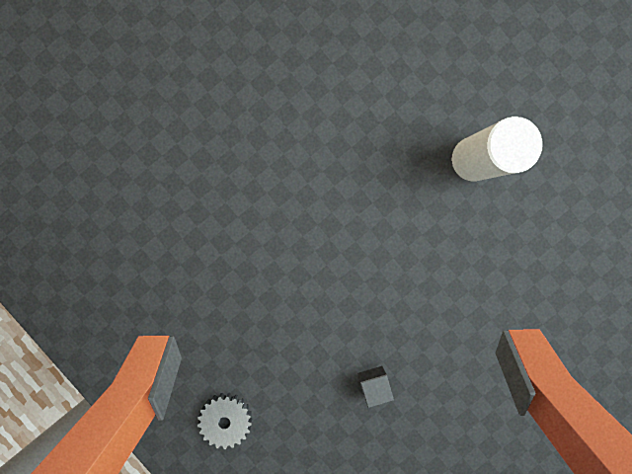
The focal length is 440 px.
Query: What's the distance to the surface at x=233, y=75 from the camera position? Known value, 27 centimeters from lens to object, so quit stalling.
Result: 27 centimeters
